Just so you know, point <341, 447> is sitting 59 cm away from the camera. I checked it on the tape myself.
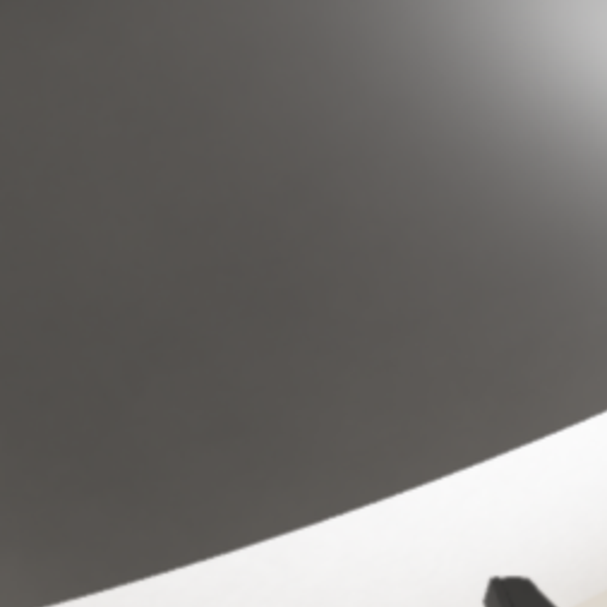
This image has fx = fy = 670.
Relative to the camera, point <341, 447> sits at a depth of 59 cm.
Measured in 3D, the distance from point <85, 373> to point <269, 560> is 248 cm.
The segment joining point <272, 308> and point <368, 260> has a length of 7 cm.
